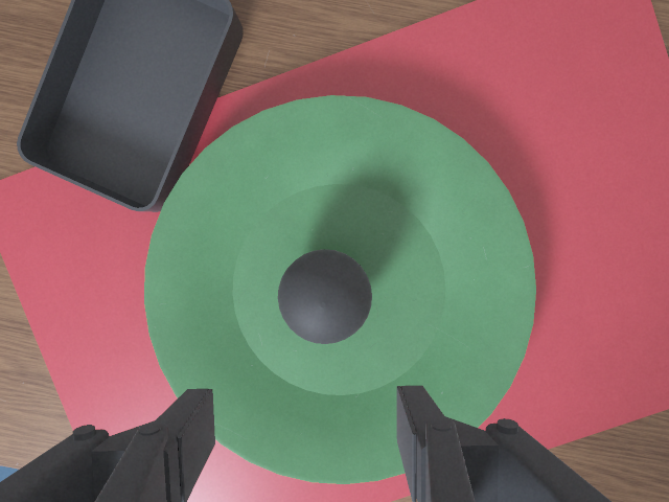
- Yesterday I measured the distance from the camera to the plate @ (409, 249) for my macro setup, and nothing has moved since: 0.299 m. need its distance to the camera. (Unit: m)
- 0.299 m.
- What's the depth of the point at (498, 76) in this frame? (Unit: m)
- 0.294 m.
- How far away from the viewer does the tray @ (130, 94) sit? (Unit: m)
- 0.296 m.
